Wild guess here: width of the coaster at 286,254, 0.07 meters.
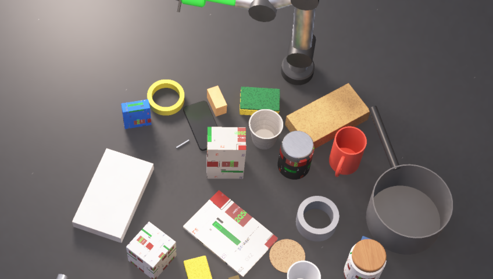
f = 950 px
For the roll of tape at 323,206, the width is 0.1 meters.
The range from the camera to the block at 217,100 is 2.52 meters.
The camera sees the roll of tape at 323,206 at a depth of 2.41 meters.
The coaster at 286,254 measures 0.09 meters across.
